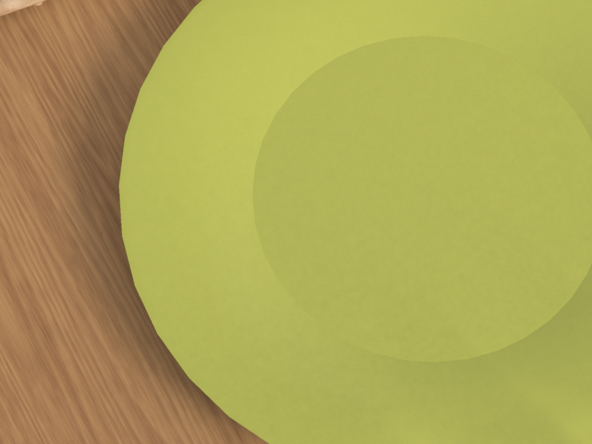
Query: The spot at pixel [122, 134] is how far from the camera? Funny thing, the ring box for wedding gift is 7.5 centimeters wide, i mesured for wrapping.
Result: 64.5 centimeters
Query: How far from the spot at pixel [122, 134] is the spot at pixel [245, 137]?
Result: 5 centimeters
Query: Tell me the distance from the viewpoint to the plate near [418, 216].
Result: 62.6 centimeters
